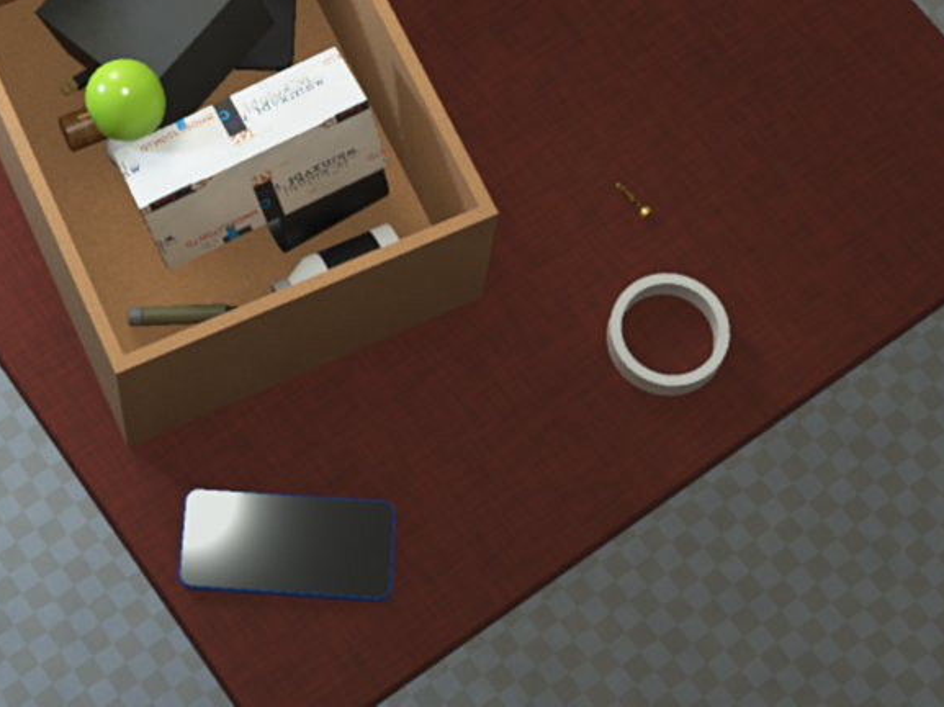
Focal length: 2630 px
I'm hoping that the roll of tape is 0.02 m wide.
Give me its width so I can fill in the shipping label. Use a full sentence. The width across the roll of tape works out to 0.09 m.
